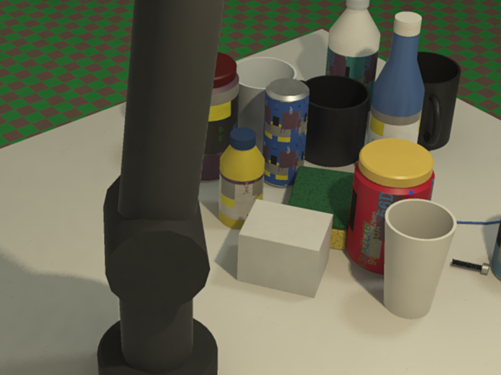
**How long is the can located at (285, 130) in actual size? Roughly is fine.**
About 14 cm.

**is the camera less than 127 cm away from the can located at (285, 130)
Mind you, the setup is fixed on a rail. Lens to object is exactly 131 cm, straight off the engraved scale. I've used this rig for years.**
No.

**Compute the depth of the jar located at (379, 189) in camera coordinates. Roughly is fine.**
About 114 cm.

